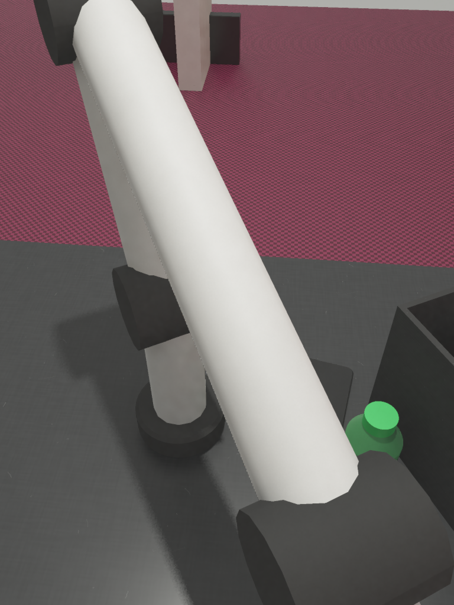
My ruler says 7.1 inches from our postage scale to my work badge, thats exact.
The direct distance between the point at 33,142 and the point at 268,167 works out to 47.2 inches.
